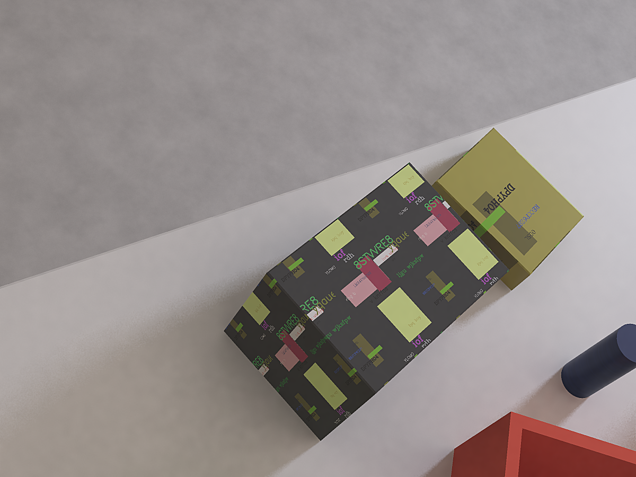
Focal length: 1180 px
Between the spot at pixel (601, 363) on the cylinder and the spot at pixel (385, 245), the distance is 0.176m.
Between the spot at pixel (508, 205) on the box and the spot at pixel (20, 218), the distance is 0.895m.
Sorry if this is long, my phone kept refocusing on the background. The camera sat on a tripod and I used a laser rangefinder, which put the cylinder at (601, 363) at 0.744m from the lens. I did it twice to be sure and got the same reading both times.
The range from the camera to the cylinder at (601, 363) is 0.744m.
